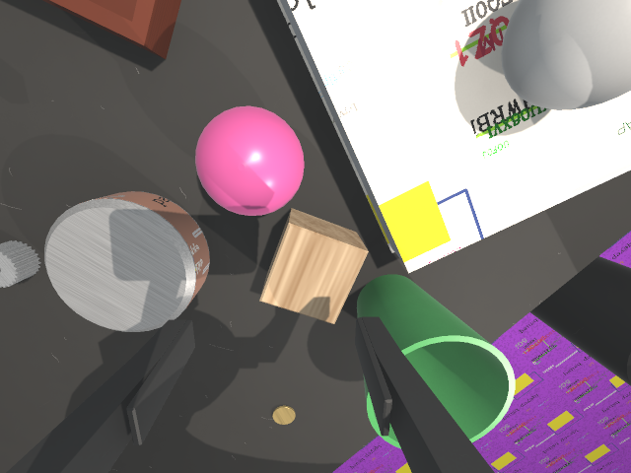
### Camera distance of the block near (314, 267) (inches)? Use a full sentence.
Seen from the camera, the block near (314, 267) lies at a depth of 6.3 inches.

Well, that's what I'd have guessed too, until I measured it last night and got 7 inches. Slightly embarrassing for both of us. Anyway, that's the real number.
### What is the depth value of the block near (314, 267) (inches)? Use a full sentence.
Relative to the camera, the block near (314, 267) sits at a depth of 7 inches.

